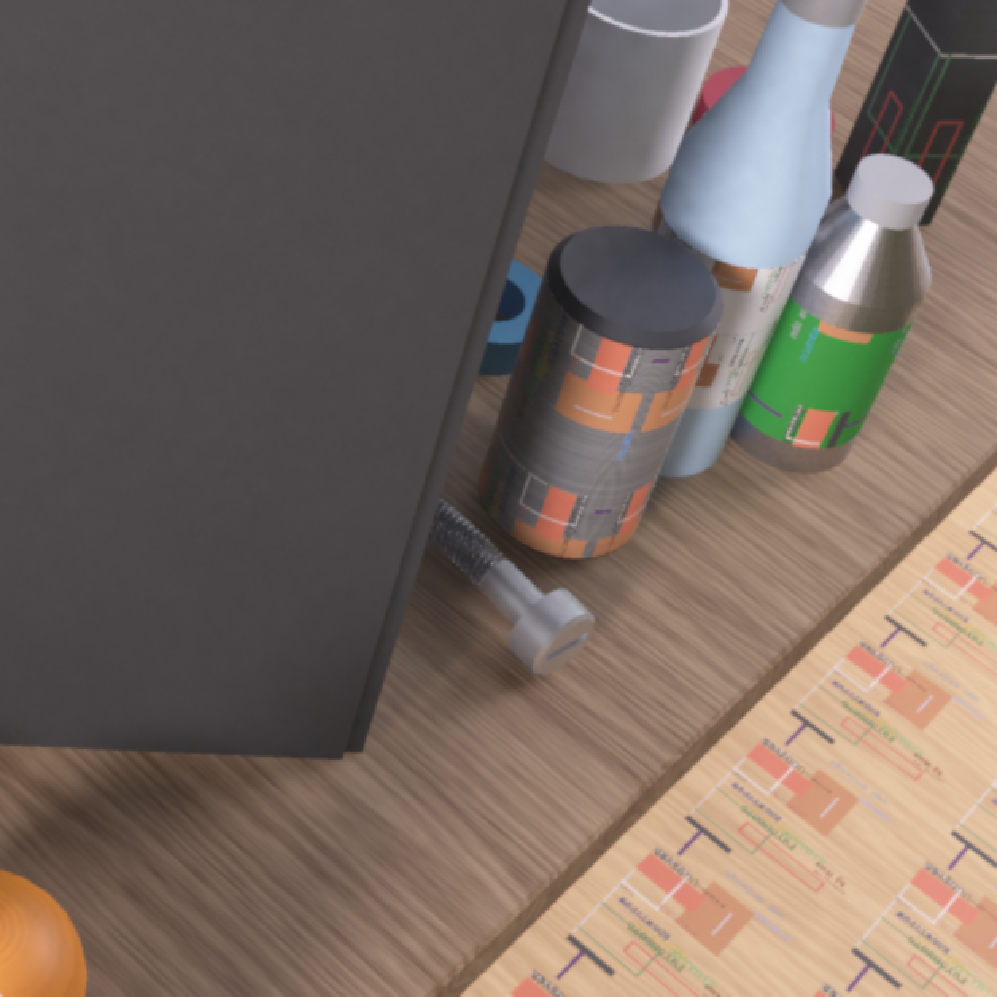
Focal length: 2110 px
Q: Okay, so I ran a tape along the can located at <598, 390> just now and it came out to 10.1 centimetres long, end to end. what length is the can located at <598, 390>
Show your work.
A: Actual size ~ 10.1 cm (given)
Answer: 10.1 cm
